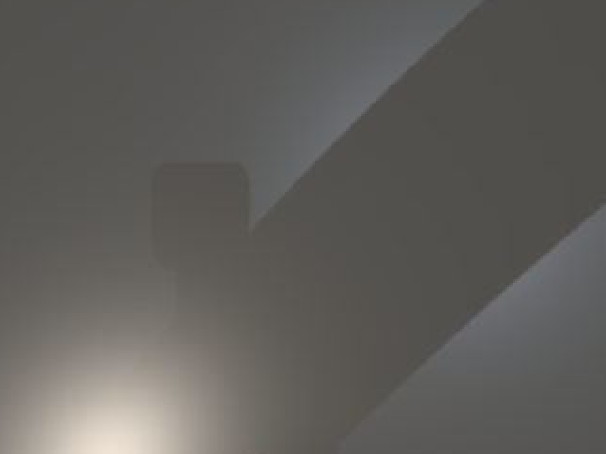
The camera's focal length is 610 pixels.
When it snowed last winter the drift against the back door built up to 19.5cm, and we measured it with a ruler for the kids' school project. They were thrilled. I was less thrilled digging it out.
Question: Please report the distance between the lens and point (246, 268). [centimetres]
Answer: 26.9

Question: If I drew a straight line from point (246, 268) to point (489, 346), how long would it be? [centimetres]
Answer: 11

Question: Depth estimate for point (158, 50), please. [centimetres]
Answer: 26.8

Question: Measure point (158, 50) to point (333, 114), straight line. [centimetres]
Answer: 8

